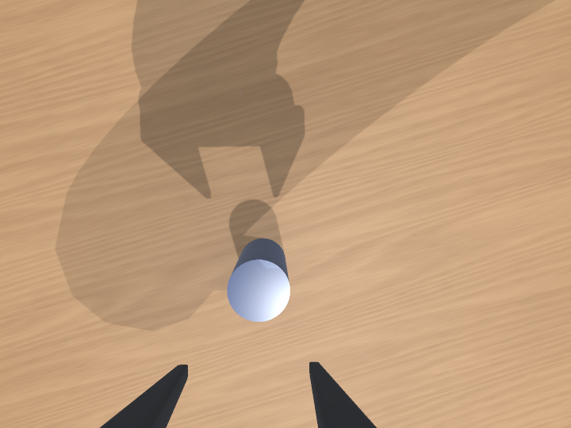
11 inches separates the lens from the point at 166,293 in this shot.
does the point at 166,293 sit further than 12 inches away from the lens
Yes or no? No
